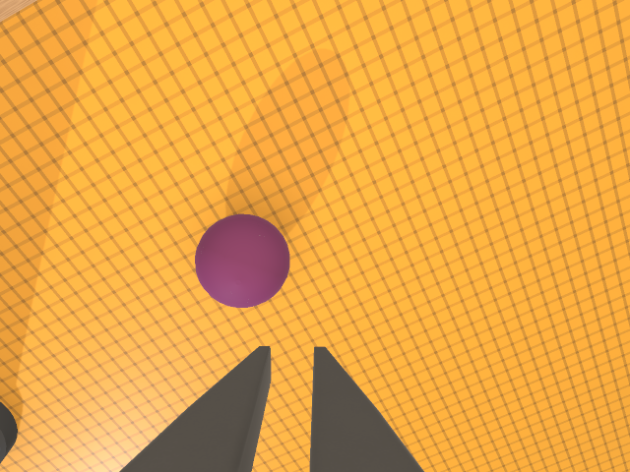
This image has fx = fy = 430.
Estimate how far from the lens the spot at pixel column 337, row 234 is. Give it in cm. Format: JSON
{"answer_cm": 34.3}
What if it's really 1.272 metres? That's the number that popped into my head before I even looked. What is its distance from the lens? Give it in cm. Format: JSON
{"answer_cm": 34.3}
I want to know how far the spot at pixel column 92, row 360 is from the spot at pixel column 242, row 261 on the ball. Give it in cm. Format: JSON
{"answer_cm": 19.5}
